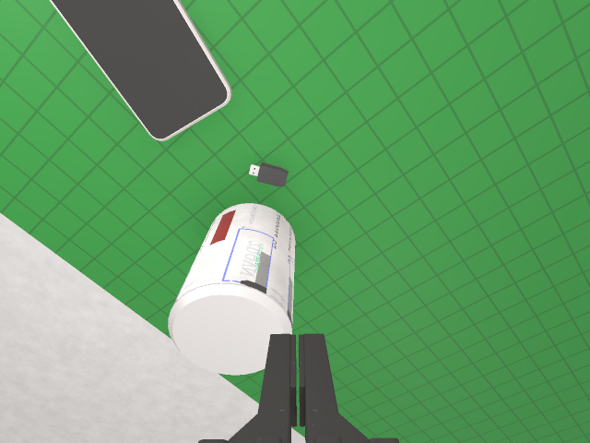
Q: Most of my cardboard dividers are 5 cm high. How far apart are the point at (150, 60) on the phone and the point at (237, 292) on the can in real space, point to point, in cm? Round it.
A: 16 cm
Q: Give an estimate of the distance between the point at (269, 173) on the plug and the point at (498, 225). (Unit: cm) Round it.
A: 20 cm
